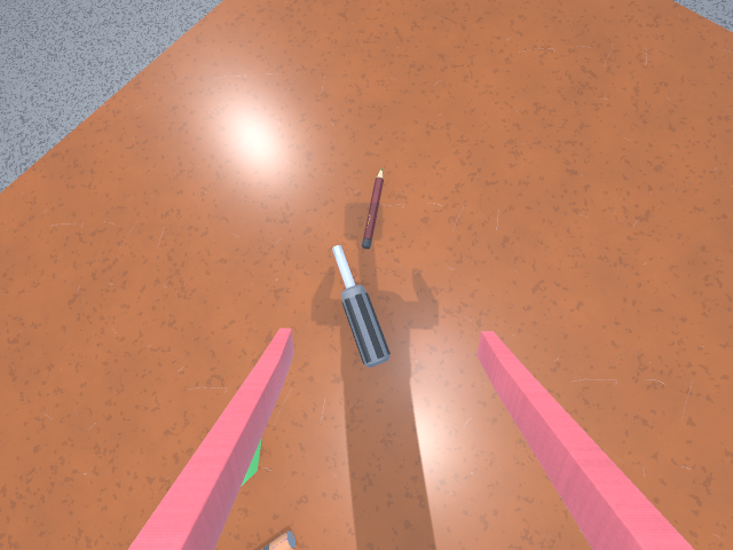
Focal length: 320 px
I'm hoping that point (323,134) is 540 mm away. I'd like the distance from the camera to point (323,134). Approximately 377 mm
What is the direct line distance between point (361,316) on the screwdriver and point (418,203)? Approximately 141 mm
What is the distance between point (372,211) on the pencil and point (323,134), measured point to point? Approximately 118 mm
